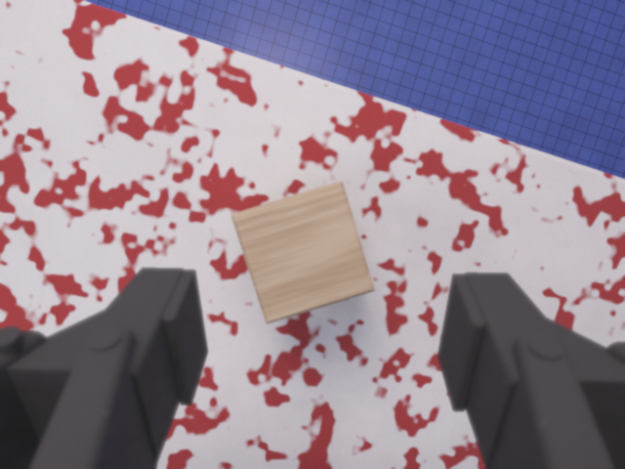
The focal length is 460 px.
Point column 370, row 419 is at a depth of 17.7 centimetres.
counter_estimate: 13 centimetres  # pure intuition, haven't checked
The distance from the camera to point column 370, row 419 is 17.7 centimetres.
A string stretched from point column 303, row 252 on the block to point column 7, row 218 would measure 11.1 centimetres.
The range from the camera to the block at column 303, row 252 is 13.5 centimetres.
